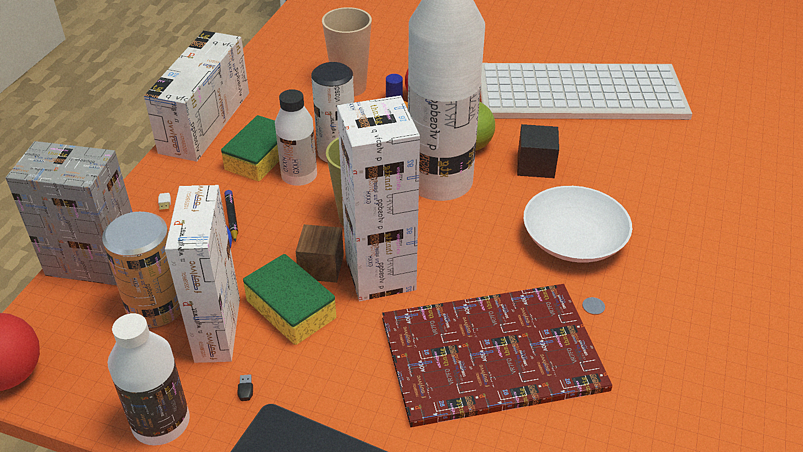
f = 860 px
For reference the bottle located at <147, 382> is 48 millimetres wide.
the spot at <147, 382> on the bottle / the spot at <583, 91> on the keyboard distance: 658 millimetres
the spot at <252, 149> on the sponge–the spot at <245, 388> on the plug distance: 310 millimetres
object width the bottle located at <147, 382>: 48 millimetres
